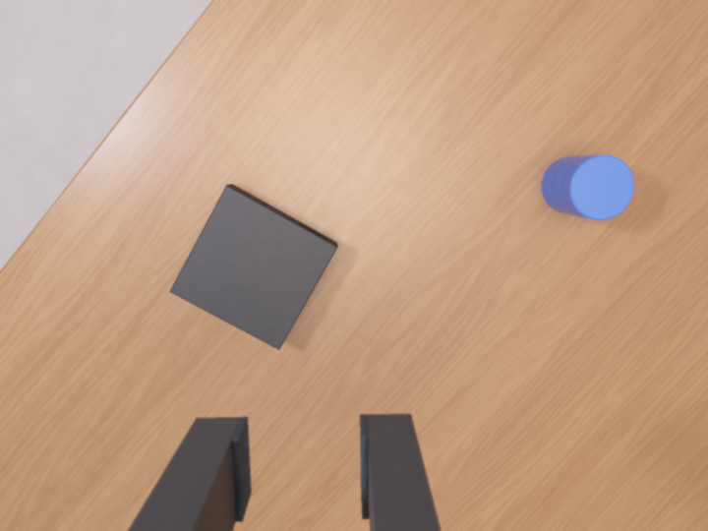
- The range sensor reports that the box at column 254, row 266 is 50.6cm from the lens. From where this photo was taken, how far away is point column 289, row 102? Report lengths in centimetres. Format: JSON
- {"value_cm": 51.6}
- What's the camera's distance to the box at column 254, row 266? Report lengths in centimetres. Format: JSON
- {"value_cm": 50.6}
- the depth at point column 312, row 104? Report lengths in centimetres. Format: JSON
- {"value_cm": 51.7}
